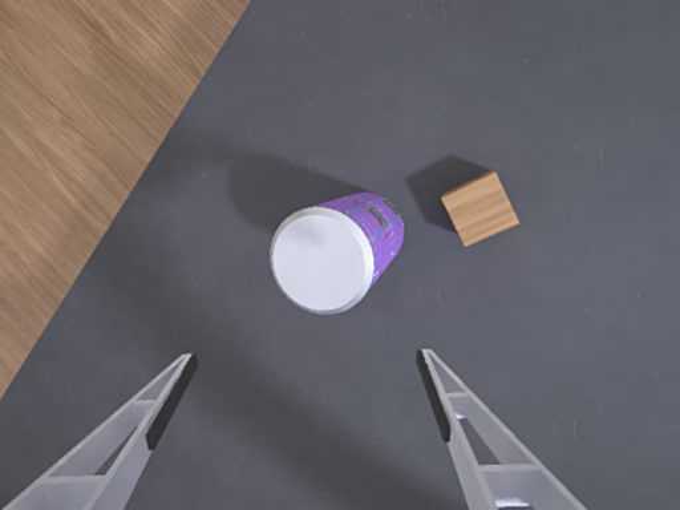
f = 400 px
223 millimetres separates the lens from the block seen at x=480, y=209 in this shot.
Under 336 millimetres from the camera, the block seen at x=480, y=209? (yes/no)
Yes.
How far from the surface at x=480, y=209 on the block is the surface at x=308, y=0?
Roughly 173 millimetres.
